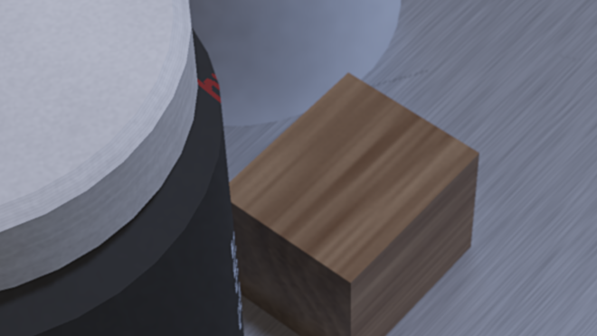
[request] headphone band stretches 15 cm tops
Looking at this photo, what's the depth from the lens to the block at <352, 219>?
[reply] I'd say 29.5 cm.
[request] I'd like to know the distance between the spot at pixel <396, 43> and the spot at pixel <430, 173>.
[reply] Around 6.3 cm, point to point.
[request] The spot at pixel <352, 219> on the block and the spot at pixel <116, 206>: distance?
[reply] About 9.5 cm, straight-line.
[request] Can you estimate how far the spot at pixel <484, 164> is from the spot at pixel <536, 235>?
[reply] Approximately 1.9 cm.
